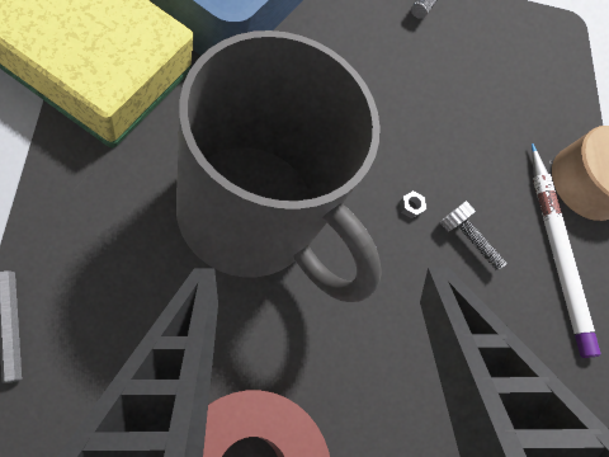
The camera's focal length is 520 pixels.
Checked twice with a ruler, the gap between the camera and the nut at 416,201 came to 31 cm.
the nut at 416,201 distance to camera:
31 cm.
